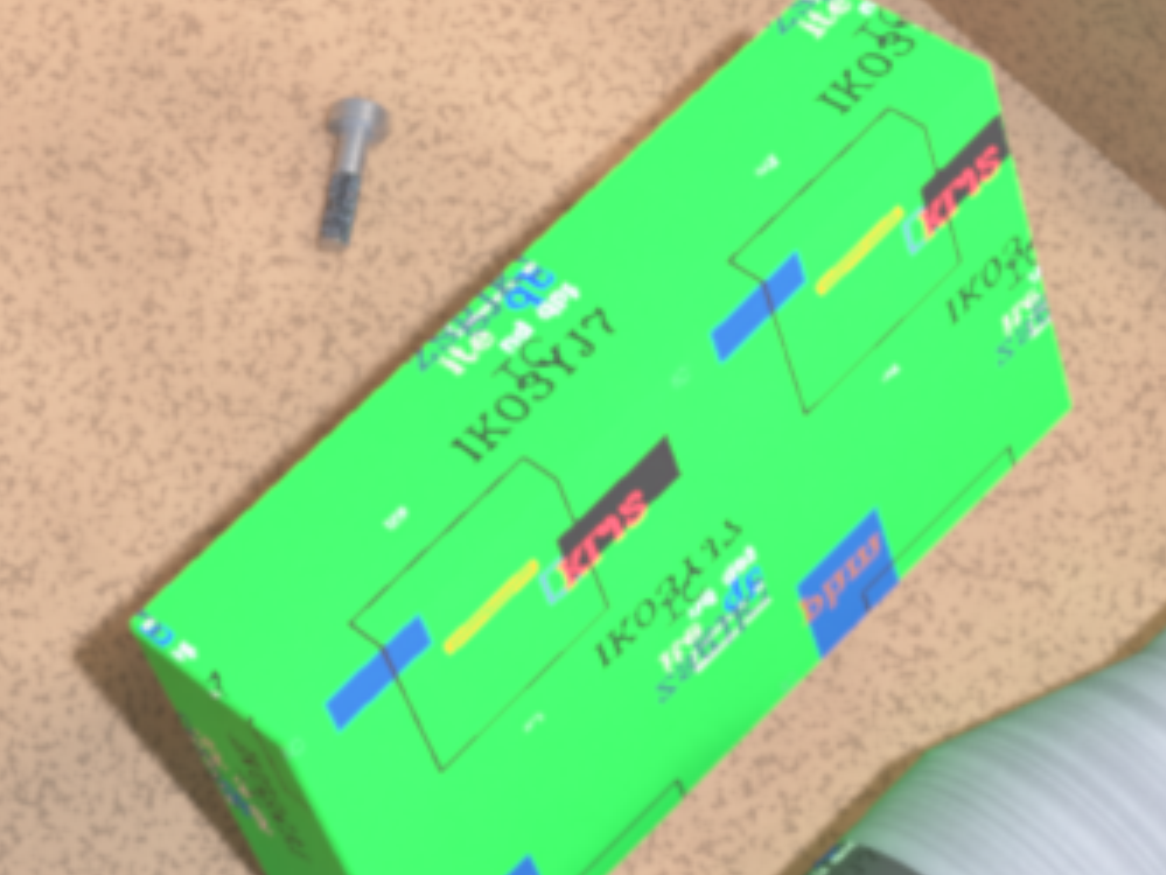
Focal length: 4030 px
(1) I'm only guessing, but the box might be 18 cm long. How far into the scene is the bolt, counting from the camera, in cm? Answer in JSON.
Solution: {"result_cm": 73.9}
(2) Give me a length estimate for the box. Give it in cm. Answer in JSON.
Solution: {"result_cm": 17.1}
